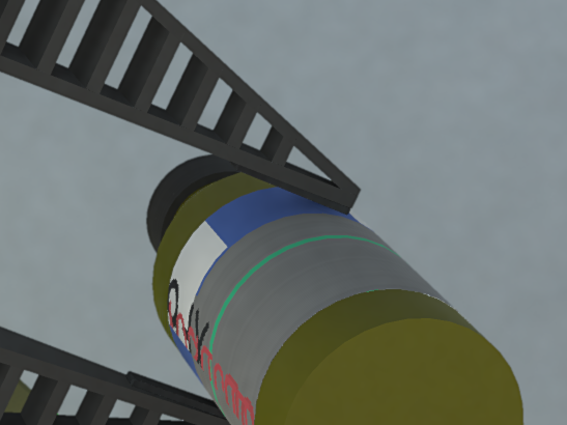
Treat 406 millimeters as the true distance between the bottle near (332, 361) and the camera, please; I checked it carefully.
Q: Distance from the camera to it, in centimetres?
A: 40.6 cm
